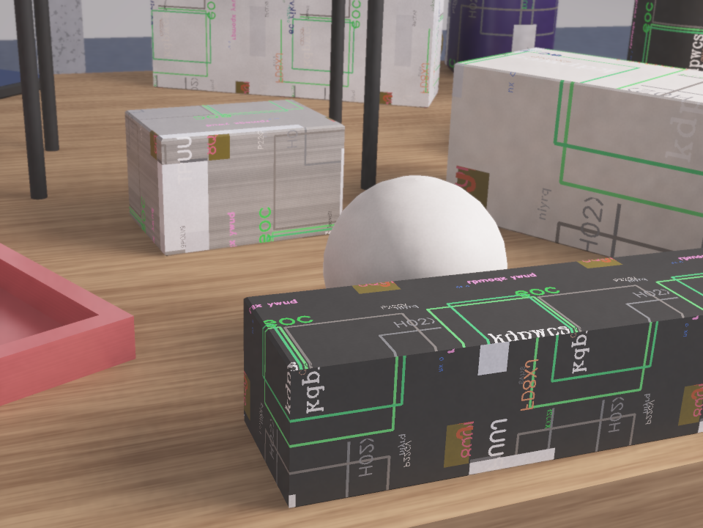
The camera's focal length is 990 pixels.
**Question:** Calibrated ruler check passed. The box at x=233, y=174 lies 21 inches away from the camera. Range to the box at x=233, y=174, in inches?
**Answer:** From what you told me, 21 inches.

